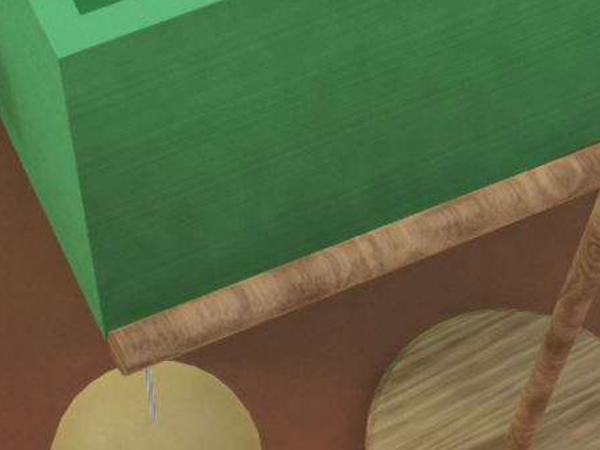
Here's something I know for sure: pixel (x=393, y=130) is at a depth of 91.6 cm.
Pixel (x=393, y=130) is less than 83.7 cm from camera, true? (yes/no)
No
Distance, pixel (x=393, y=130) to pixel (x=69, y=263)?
I get 22.6 cm.
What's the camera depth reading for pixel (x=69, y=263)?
The depth is 99.4 cm.
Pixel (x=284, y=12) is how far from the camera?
It's 76.8 cm away.
